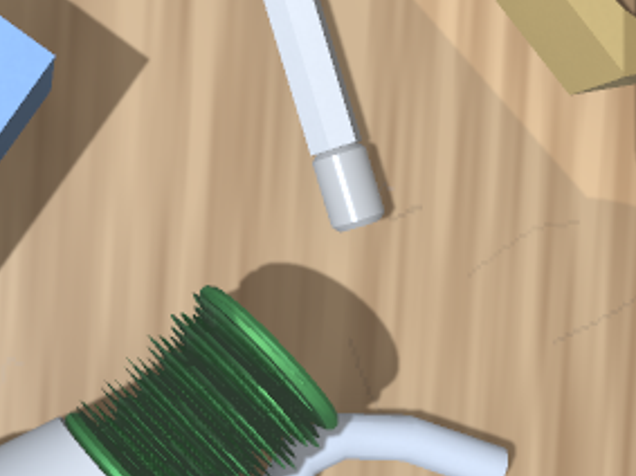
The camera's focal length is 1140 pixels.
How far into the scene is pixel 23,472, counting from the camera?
approx. 0.131 m
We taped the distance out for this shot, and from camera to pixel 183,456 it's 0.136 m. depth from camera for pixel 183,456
0.136 m
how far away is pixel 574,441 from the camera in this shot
approx. 0.183 m
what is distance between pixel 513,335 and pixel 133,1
approx. 0.077 m
